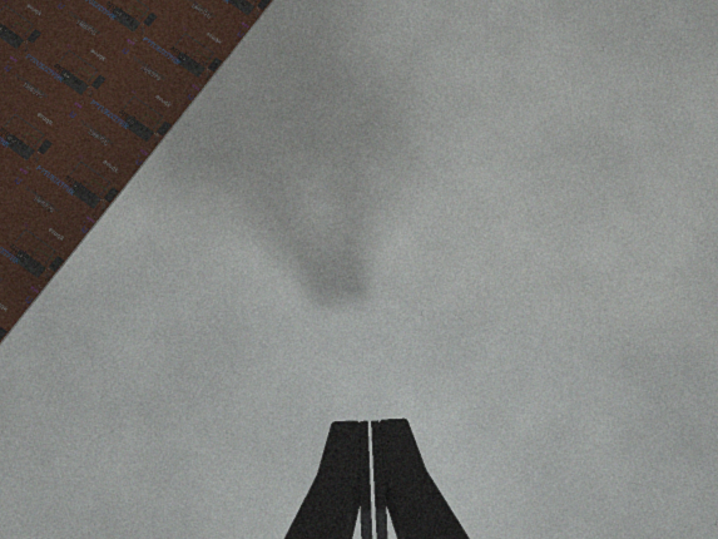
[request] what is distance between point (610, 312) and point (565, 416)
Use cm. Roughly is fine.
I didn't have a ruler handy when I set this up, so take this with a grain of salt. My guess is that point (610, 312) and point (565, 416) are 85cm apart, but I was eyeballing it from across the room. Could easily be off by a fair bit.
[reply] 5cm
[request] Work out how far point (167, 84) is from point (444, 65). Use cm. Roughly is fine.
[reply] 107cm
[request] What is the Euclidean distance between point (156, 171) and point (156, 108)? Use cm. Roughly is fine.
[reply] 102cm
